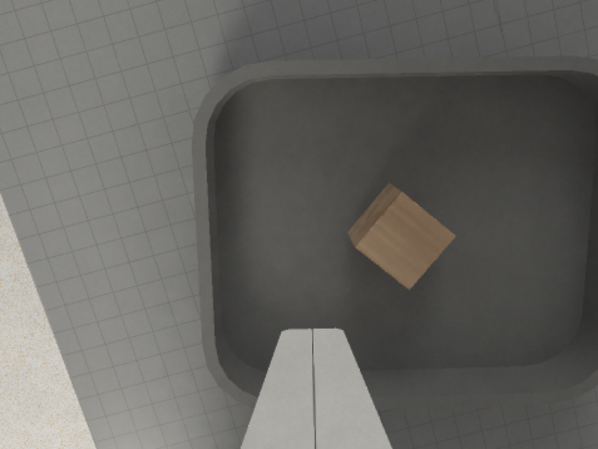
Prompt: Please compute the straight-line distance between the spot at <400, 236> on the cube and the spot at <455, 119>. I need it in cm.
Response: 6.1 centimeters

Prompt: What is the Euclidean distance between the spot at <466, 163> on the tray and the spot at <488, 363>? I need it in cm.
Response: 9.6 centimeters

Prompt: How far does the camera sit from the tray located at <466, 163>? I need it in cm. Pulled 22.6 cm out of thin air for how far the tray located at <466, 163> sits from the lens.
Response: 24.9 centimeters

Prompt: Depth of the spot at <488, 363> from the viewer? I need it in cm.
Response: 26.8 centimeters

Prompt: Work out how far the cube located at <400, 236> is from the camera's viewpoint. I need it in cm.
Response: 22.4 centimeters

